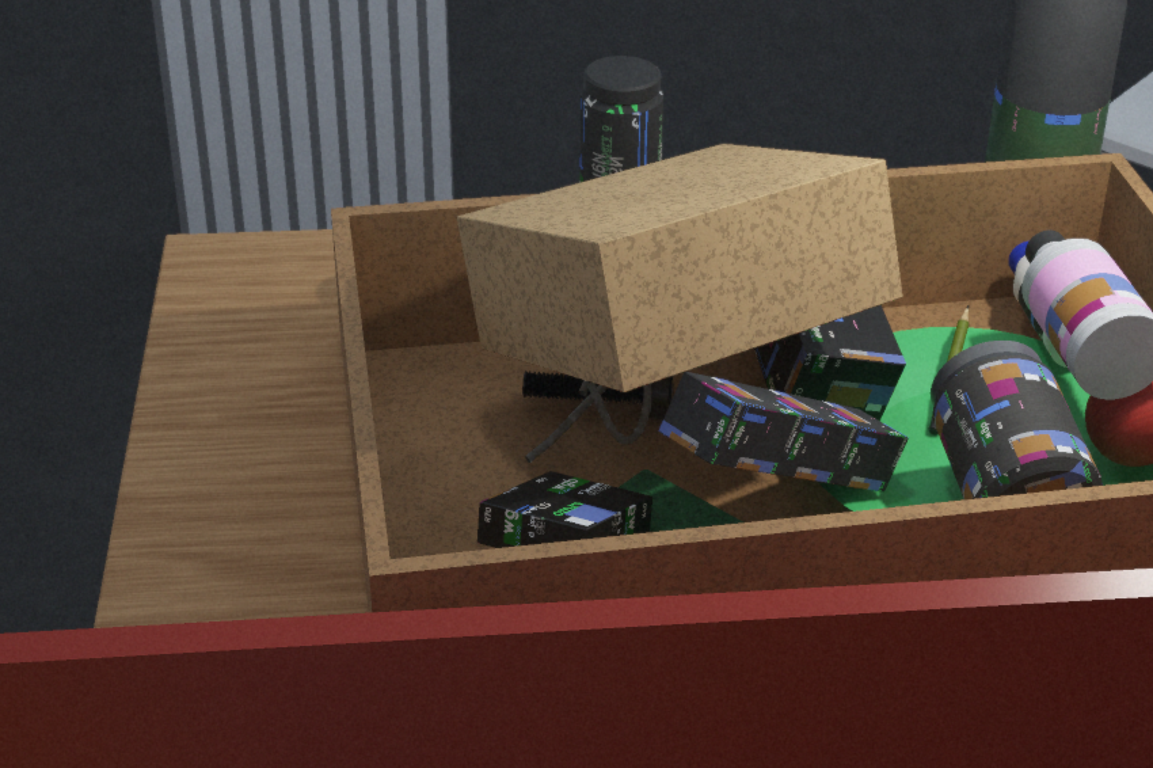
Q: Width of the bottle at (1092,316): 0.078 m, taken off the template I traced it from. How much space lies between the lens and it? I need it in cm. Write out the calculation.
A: Physical size: about 7.8 cm (your figure)
Edges: (1048, 338), (1130, 284)
Size in the image = sqrt((1130 - 1048)^2 + (338 - 284)^2) = 98 px
Focal length: about 1940 px
Distance from the camera = focal length * physical size / size in the image = 1940 * 7.8 / 98 = 154.4 cm
